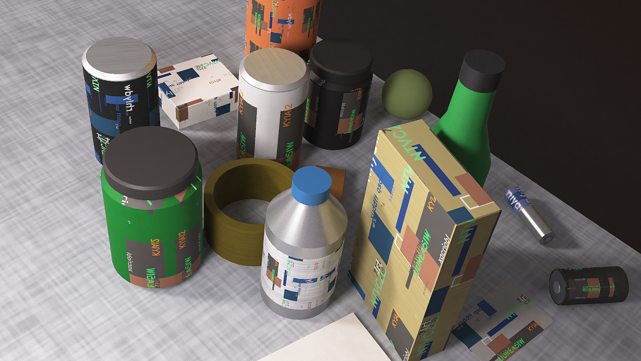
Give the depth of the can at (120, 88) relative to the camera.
65.8 cm from the camera.
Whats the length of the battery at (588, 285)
Probably 6.9 cm.
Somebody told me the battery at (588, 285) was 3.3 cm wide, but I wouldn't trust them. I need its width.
Maybe 3.2 cm.
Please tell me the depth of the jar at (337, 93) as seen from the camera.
73.2 cm from the camera.
